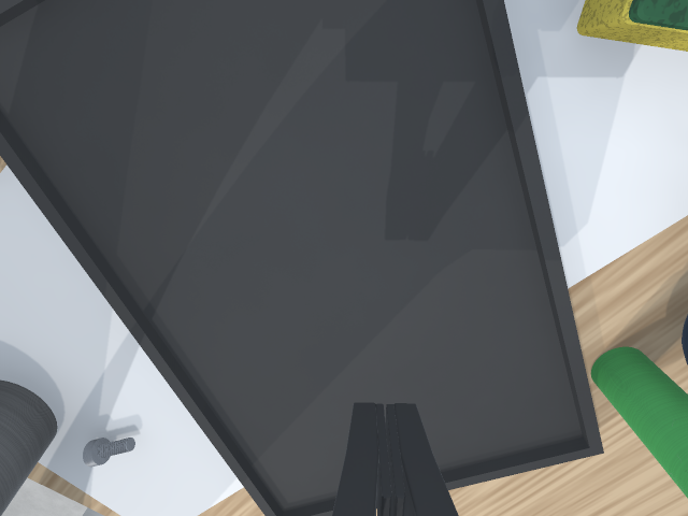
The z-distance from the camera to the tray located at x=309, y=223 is 18 cm.
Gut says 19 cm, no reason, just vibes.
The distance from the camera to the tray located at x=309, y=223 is 18 cm.
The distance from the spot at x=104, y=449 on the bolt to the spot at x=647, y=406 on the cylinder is 29 cm.
